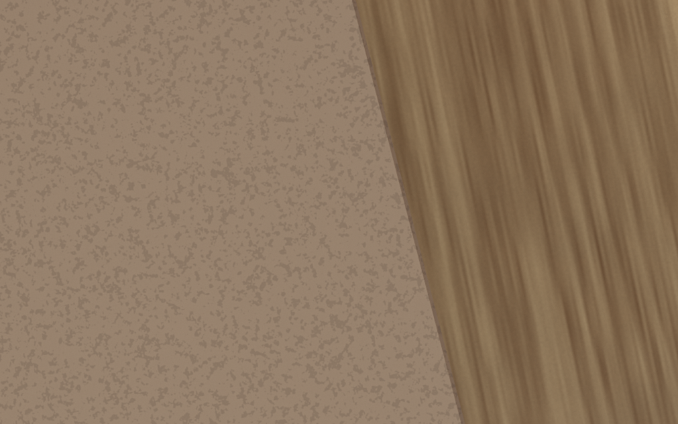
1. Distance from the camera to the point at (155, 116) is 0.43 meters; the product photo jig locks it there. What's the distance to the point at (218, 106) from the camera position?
0.43 meters
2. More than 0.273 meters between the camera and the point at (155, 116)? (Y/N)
Y
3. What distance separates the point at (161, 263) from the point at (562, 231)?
0.141 meters
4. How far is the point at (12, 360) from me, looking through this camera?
0.43 meters
